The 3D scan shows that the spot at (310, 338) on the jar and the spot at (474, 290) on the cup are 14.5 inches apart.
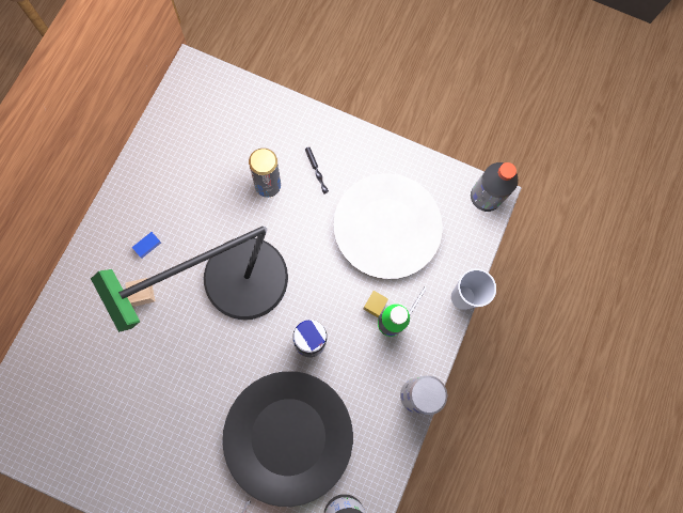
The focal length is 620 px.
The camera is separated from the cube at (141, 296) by 47.9 inches.
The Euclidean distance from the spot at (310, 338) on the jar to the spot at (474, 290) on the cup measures 14.5 inches.
